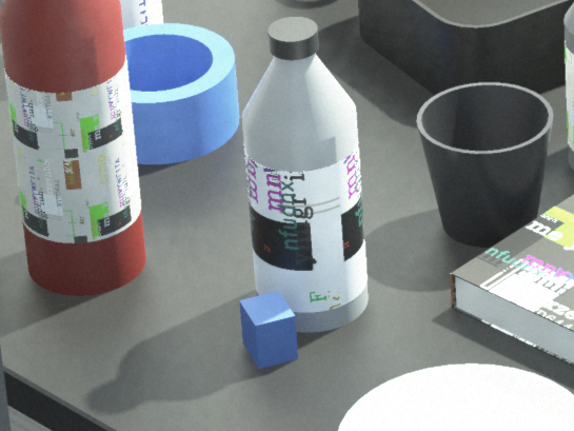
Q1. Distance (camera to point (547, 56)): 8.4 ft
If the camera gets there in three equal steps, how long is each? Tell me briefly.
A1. It works out to 2.8 ft.

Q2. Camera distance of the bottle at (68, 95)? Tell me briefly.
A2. 7.6 ft from the camera.

